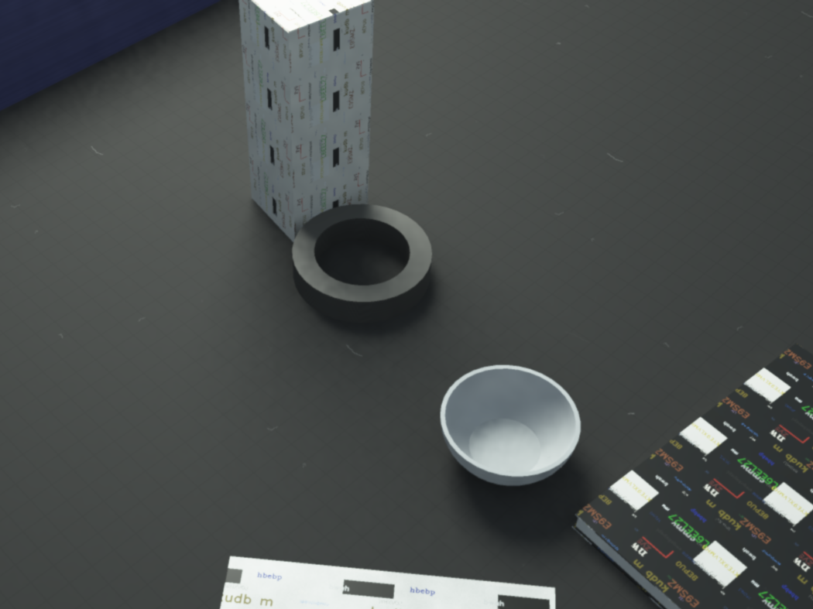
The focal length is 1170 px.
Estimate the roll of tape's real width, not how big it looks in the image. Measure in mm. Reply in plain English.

That'd be about 108 millimeters.

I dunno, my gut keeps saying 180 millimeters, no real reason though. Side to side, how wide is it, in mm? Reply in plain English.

That'd be about 108 millimeters.

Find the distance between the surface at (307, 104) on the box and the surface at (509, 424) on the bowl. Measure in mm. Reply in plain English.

They're about 277 millimeters apart.

